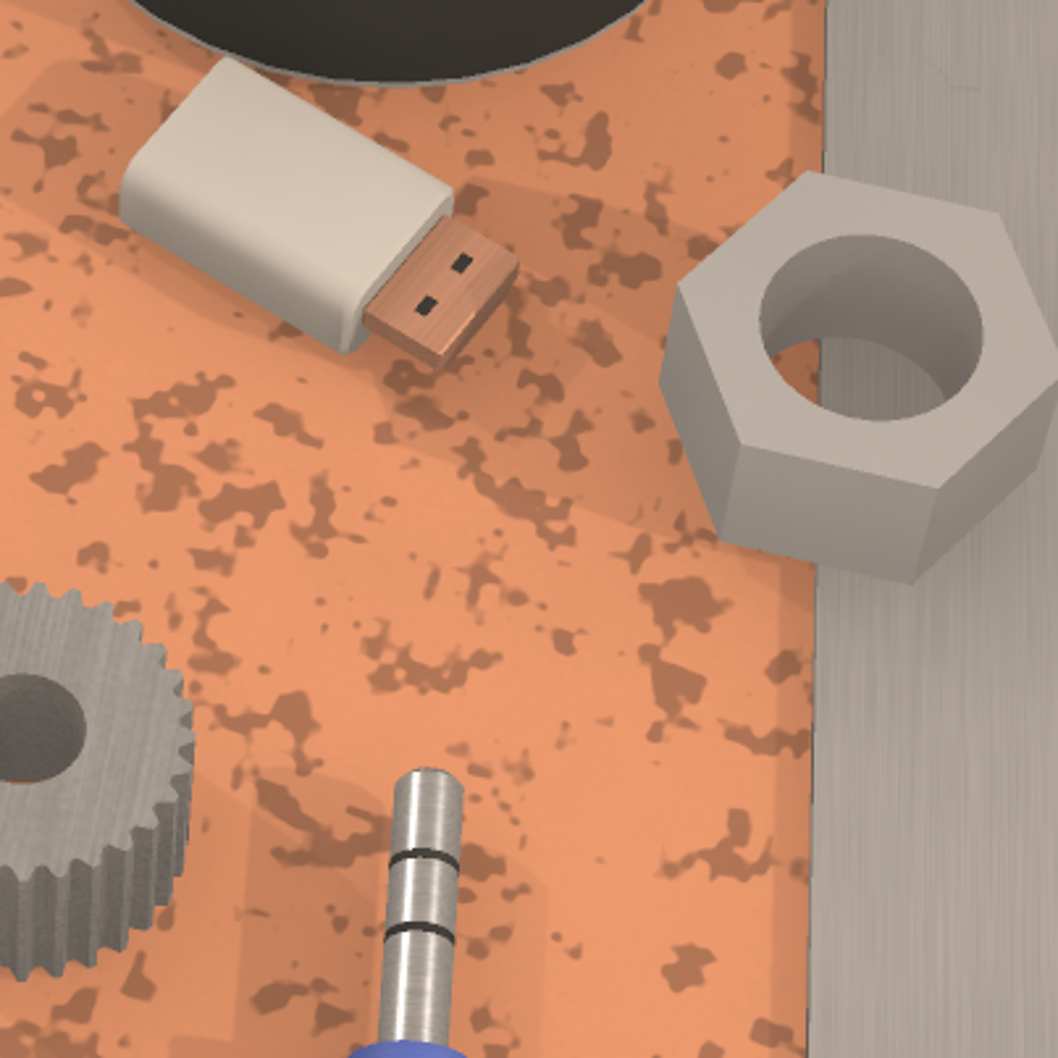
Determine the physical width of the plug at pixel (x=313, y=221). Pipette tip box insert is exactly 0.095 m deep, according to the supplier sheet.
0.02 m wide.
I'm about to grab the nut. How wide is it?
I'd say 0.036 m.
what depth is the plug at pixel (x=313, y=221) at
0.538 m from the camera.
